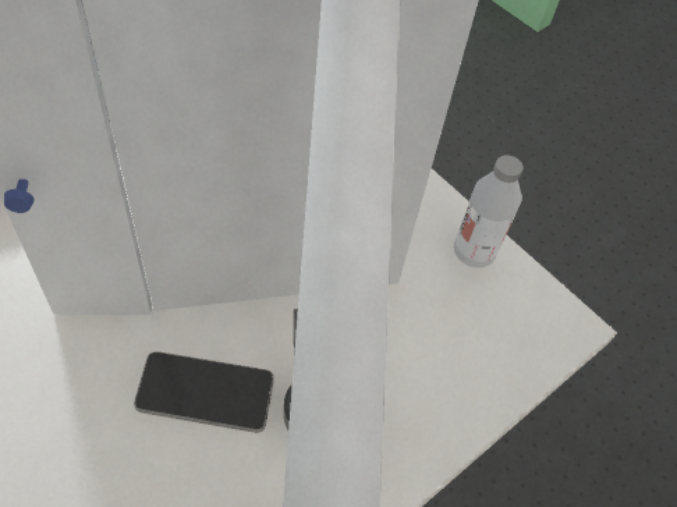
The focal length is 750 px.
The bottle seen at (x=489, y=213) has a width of 2.1 in.
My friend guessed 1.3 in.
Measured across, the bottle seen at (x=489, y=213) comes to 2.1 in.
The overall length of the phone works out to 5.9 in.
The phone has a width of 2.8 in.
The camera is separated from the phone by 33.8 in.
